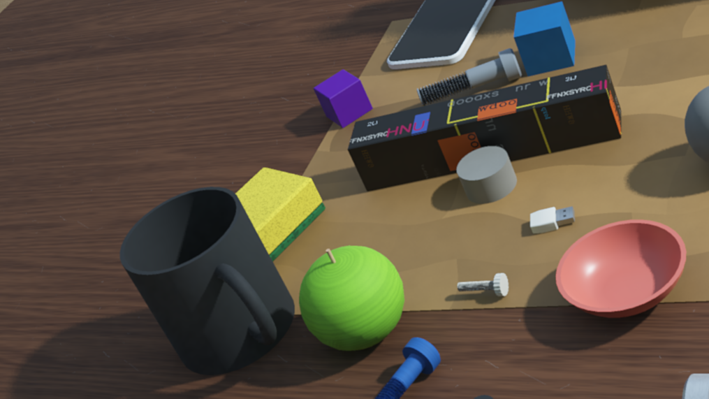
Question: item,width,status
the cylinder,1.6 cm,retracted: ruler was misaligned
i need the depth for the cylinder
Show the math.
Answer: Physical size ≈ 3.7 cm
Edges: (462, 185), (511, 164)
Size in the image = √((511 - 462)² + (185 - 164)²) = 53 px
Focal length ≈ 1280 px
Depth = focal length × physical size / size in the image = 1280 × 3.7 / 53 = 89.4 cm
